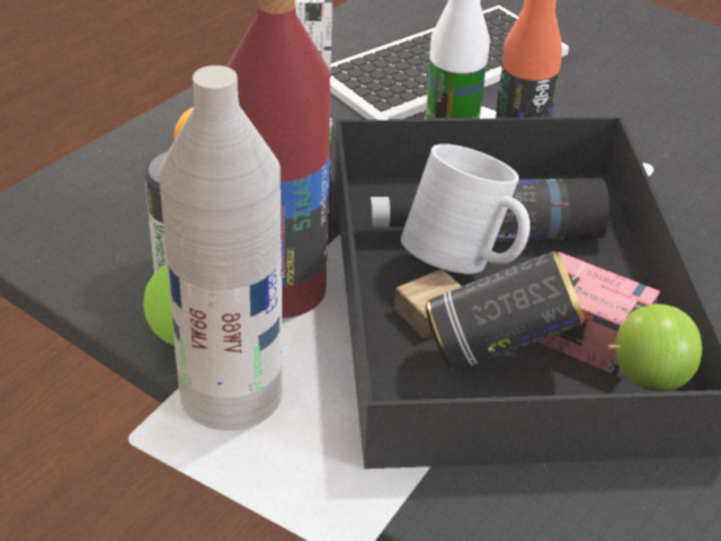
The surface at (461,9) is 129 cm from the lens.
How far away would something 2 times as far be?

258 cm.

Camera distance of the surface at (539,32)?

128.9 cm.

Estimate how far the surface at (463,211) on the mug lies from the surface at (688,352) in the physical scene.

26 cm.

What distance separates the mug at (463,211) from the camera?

114.7 cm.

